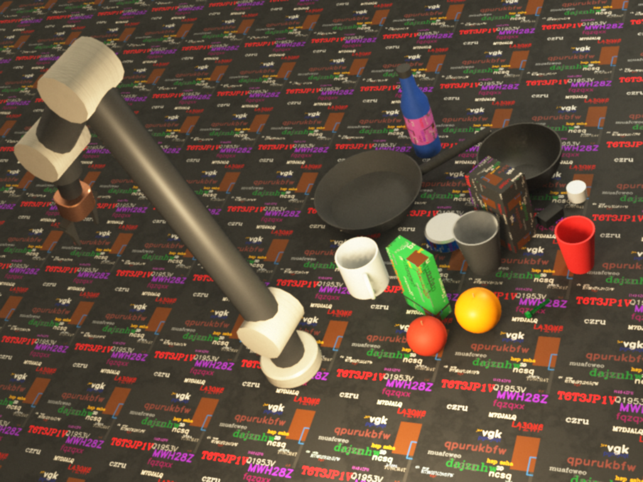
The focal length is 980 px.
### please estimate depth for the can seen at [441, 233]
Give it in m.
1.94

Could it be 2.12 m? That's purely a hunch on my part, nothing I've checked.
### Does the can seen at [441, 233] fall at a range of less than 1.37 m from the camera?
Nope.

